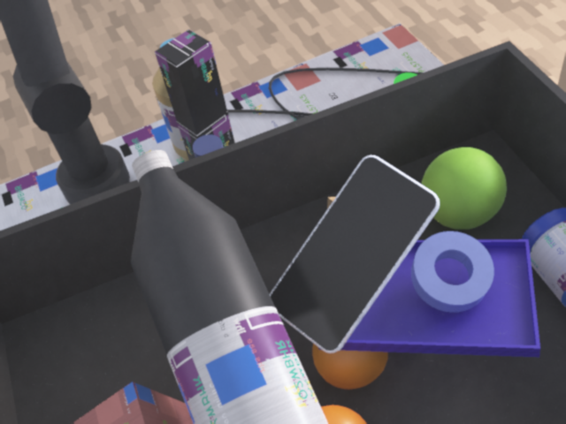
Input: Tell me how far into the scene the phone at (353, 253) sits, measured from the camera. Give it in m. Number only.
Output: 0.568
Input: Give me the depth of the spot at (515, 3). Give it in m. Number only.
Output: 2.218
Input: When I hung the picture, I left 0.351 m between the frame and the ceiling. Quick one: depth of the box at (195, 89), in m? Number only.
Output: 0.68
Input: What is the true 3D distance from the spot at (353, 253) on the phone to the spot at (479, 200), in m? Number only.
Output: 0.171
